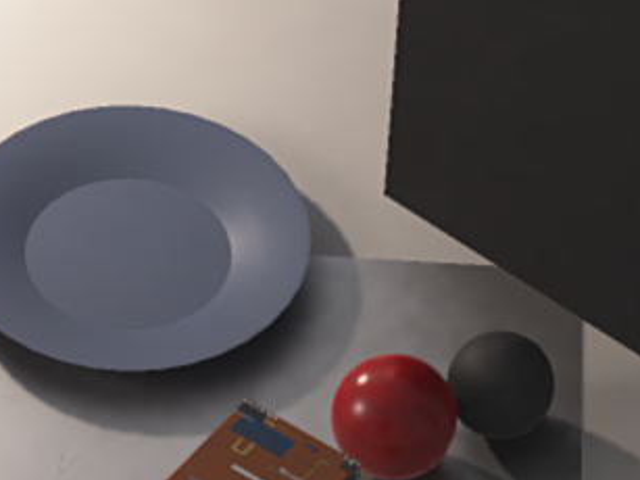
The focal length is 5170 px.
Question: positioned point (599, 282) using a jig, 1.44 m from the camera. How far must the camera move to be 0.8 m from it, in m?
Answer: 0.64 m

